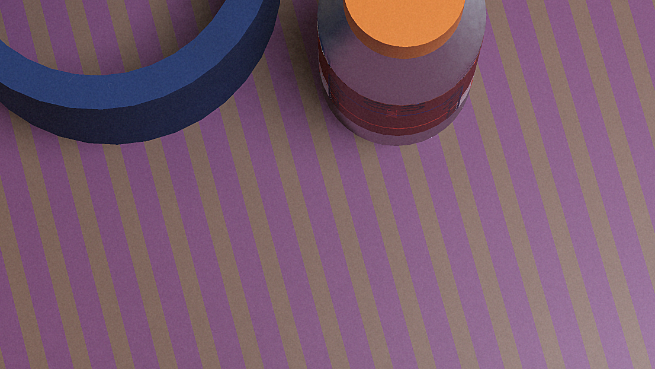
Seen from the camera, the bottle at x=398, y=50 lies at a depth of 60.4cm.
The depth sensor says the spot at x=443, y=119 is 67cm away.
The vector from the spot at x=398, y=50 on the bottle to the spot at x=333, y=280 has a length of 10cm.
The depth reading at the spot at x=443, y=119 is 67cm.
